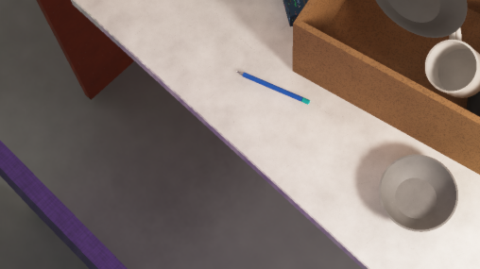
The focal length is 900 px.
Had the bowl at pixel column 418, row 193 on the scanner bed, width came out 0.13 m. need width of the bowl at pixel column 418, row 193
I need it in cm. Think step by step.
Real span = 13.0 cm (given)
No estimate is needed, so the answer is 13.0 cm.
